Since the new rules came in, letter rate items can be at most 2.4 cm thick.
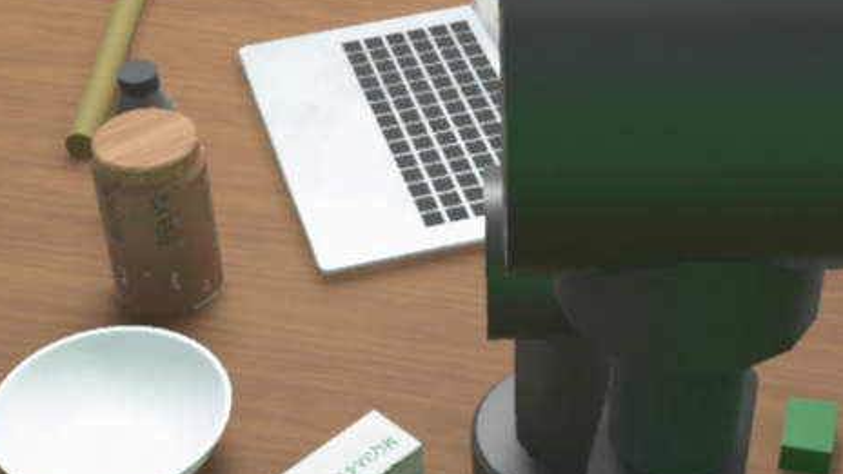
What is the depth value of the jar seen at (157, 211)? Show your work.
Actual span: about 7.7 cm
Edge pixels: (101, 223), (212, 201)
Apparent span = sqrt((212 - 101)^2 + (223 - 201)^2) = 113 px
Focal length: about 1740 px
Distance = focal length * actual span / apparent span = 1740 * 7.7 / 113 = 118.6 cm
